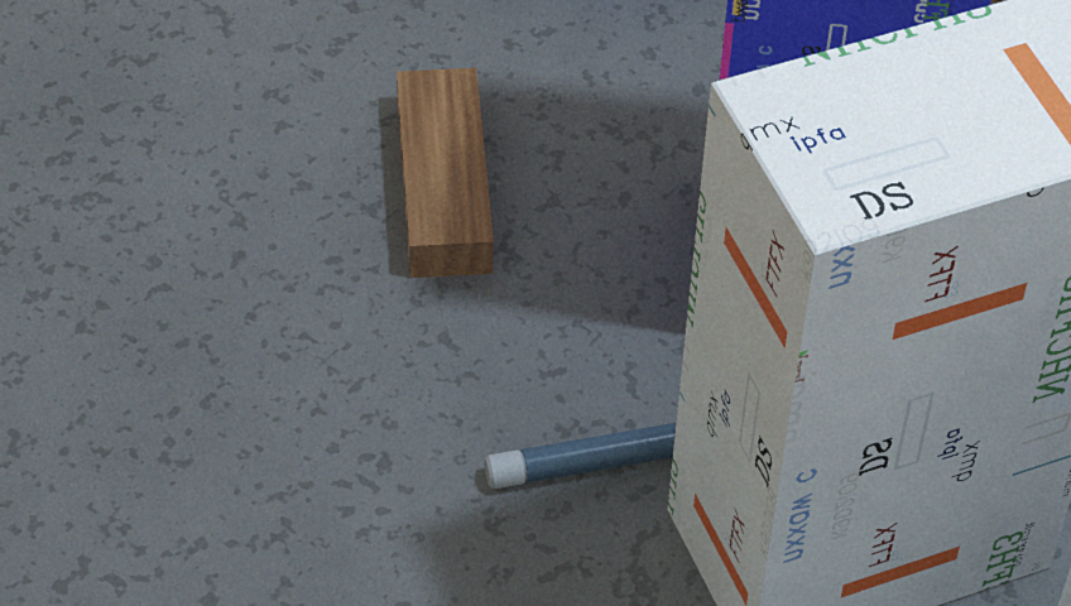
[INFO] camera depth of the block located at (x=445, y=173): 844 millimetres
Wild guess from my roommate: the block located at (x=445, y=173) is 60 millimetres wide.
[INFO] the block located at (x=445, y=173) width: 26 millimetres
